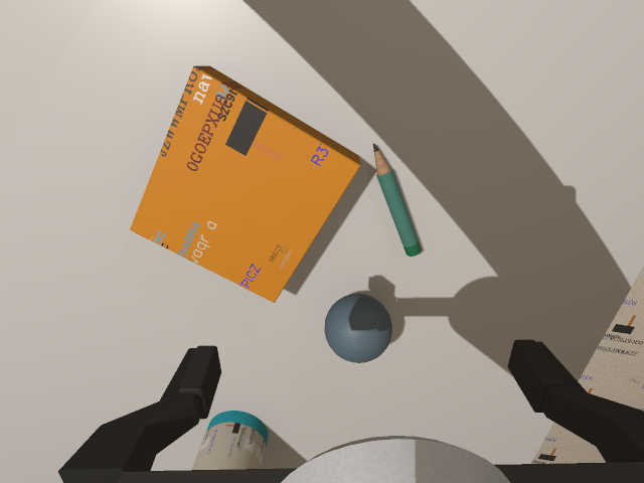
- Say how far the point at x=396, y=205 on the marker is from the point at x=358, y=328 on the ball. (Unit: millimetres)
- 98mm
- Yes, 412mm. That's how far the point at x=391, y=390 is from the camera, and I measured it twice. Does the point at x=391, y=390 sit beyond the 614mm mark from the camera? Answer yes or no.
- No
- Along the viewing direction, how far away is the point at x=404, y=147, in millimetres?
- 306mm
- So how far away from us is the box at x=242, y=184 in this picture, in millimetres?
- 288mm
